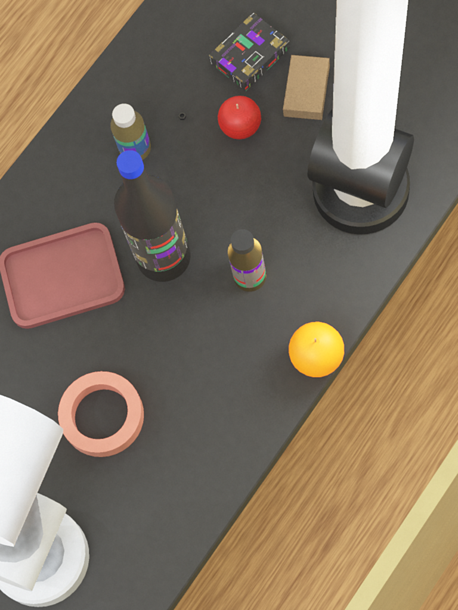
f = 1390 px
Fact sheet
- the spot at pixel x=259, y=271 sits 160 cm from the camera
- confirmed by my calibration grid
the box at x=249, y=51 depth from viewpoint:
173.2 cm.
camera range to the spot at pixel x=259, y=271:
160 cm.
